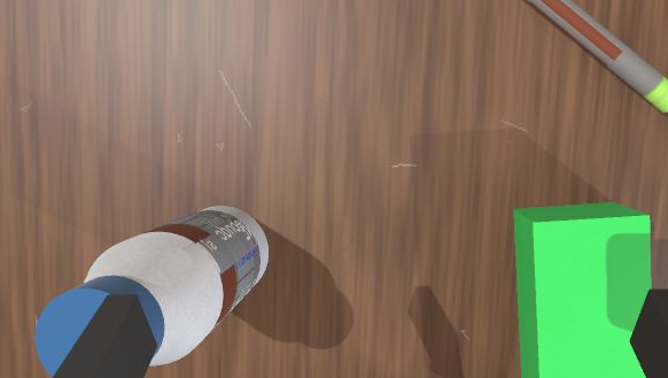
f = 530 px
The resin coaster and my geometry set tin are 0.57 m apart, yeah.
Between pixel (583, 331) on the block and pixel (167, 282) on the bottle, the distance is 0.158 m.
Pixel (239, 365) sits 0.266 m from the camera.
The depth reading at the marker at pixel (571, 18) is 0.218 m.
